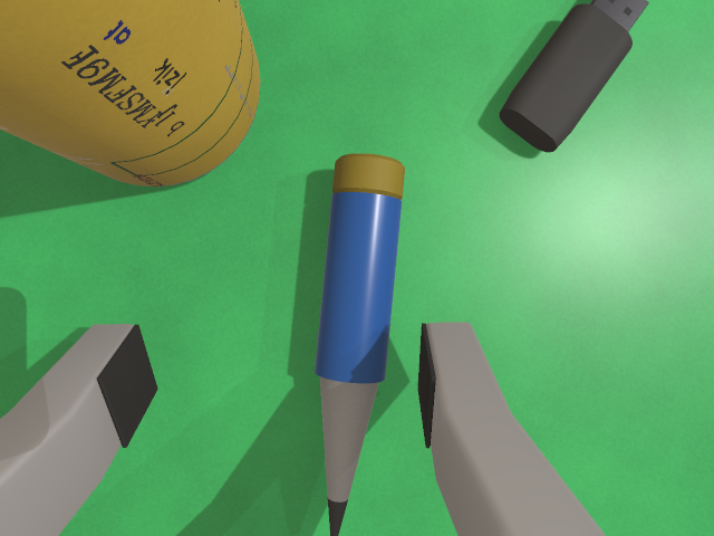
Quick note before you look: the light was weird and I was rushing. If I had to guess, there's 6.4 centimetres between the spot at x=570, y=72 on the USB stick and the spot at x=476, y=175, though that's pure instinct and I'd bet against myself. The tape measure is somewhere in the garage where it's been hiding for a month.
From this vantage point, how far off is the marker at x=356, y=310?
Roughly 10.8 centimetres.
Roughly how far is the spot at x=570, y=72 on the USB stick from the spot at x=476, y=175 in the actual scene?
Roughly 3.3 centimetres.
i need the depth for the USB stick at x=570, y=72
Roughly 11.9 centimetres.
